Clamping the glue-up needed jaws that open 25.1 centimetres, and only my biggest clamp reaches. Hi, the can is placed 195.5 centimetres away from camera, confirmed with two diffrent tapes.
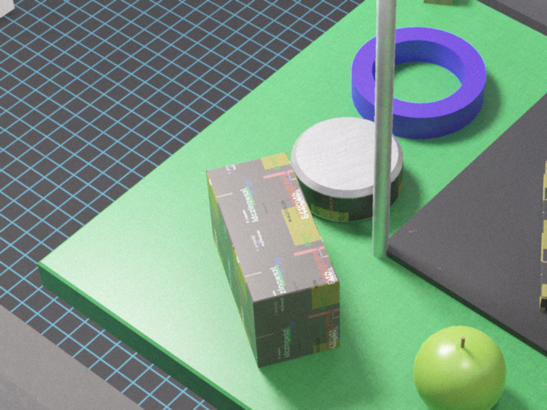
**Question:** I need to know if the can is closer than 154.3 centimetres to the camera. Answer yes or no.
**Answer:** No.

